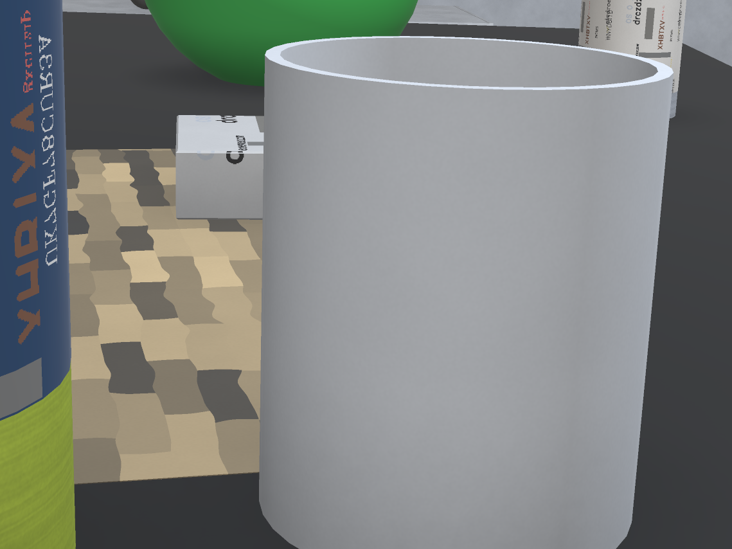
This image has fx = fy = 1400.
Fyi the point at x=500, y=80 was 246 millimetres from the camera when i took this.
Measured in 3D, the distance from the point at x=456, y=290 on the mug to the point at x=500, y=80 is 64 millimetres.
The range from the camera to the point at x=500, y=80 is 246 millimetres.
